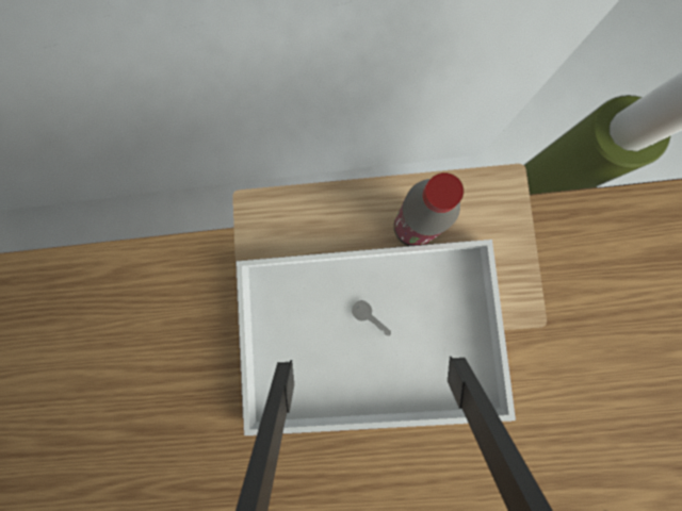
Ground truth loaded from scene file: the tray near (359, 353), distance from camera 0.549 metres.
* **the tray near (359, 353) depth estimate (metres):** 0.549
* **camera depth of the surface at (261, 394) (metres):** 0.553
